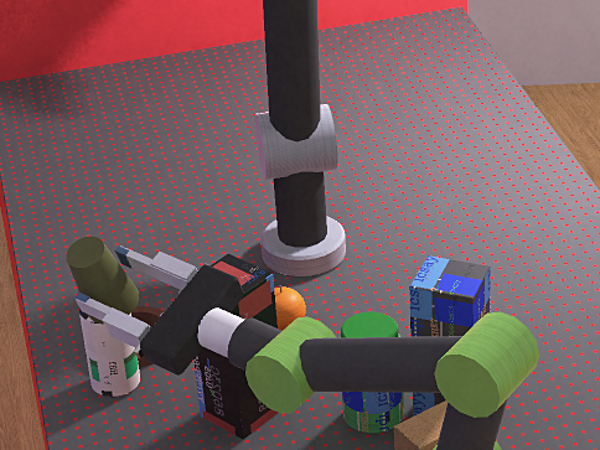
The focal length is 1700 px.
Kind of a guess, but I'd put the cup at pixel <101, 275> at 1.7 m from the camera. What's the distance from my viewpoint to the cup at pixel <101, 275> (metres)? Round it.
1.9 m
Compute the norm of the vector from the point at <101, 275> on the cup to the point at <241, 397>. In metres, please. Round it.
0.2 m
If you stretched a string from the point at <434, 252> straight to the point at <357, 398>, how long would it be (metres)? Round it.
0.4 m
